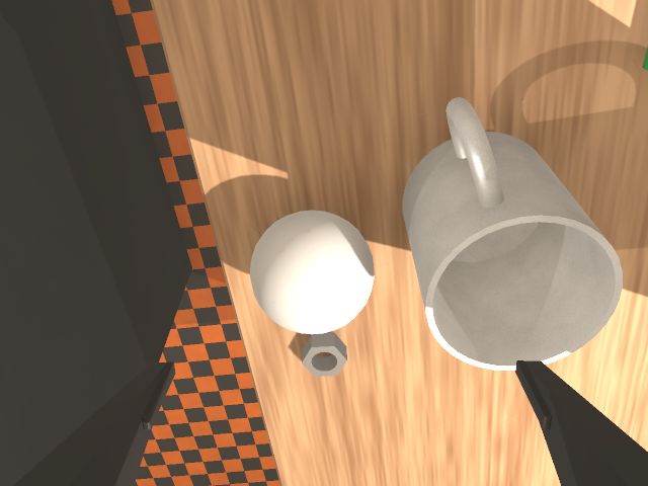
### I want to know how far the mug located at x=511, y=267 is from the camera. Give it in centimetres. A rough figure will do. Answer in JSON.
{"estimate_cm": 32}

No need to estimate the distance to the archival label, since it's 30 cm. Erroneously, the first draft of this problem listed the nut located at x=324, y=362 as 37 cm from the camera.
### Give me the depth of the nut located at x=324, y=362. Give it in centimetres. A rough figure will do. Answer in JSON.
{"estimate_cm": 38}

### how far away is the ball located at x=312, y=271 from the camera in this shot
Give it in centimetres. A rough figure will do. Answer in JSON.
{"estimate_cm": 28}

